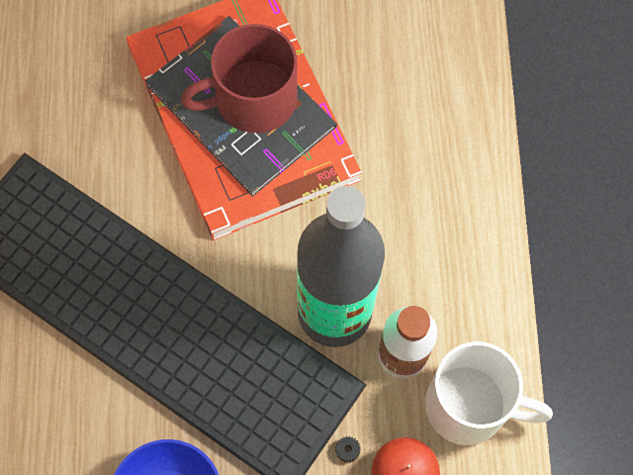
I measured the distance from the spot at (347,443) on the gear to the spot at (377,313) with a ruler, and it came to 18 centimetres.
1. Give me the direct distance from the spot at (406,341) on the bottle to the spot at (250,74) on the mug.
45.3 centimetres.
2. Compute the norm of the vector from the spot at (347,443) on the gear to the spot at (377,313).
18 centimetres.
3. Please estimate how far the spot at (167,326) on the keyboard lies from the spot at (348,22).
51.8 centimetres.
